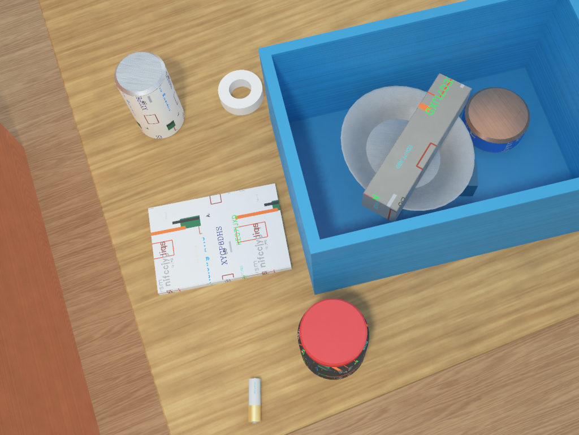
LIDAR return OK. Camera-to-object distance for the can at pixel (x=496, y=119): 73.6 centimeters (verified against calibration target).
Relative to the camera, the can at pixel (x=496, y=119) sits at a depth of 73.6 centimeters.
